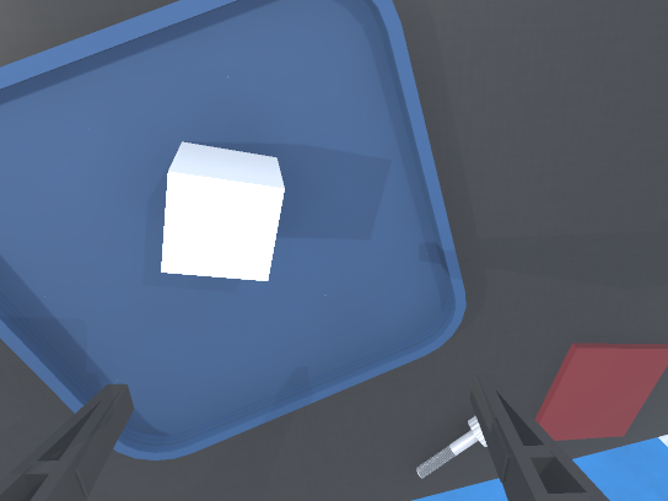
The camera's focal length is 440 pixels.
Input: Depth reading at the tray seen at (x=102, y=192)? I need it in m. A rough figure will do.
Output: about 0.18 meters
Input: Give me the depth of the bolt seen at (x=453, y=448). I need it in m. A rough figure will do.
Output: about 0.3 meters
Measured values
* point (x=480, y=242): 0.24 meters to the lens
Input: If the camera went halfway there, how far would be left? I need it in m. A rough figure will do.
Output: 0.12 meters
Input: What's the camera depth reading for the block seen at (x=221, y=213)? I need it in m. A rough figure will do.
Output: about 0.16 meters
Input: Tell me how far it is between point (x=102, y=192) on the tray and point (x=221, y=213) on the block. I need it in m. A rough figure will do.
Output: about 0.06 meters
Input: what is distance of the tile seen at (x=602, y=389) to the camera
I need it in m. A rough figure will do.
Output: about 0.32 meters
